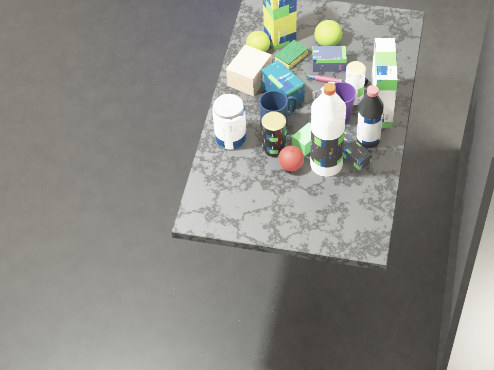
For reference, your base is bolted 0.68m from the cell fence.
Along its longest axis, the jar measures 0.16m.
